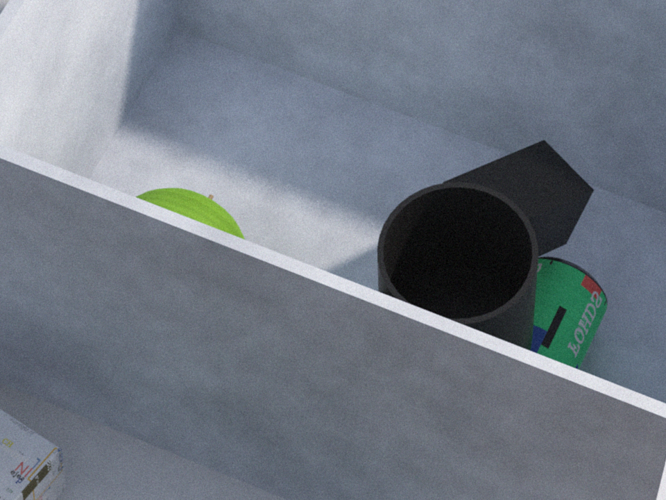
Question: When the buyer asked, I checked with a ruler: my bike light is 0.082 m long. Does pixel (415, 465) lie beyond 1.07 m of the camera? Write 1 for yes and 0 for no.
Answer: 1

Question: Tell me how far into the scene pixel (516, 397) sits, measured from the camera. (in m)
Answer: ~1.34 m

